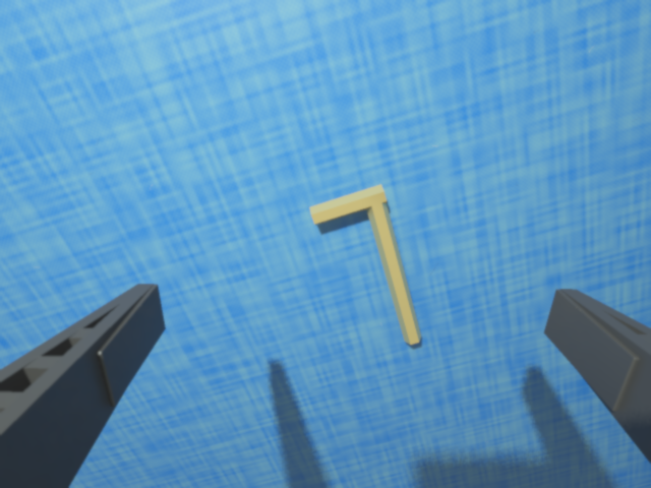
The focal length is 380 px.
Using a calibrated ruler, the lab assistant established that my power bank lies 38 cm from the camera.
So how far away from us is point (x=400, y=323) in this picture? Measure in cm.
19.3 cm
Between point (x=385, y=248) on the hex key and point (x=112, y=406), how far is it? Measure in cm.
12 cm
